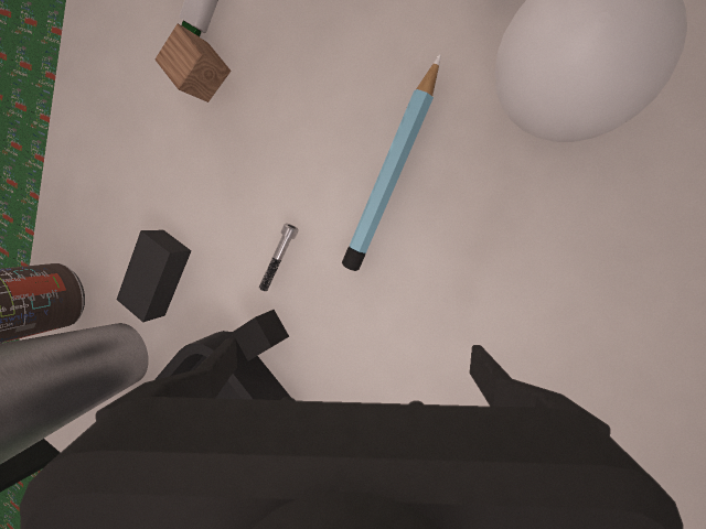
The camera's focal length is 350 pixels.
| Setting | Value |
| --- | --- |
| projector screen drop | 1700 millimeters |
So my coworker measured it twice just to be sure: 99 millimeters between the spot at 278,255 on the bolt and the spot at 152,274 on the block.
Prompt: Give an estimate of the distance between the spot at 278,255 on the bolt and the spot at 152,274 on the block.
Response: 99 millimeters

